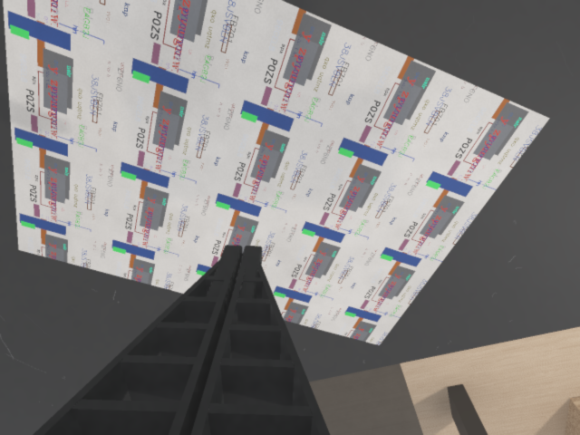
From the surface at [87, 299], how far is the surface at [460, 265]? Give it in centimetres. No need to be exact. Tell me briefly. Looks like 29 centimeters.
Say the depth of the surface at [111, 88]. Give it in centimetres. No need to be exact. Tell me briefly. Approximately 18 centimeters.
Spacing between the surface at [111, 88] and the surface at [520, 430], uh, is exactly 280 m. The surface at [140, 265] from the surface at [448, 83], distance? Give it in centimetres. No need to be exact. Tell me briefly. Estimated: 24 centimeters.
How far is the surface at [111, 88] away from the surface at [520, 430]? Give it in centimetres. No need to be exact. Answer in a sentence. 280 m can't be right. It looks like about 275 centimeters.
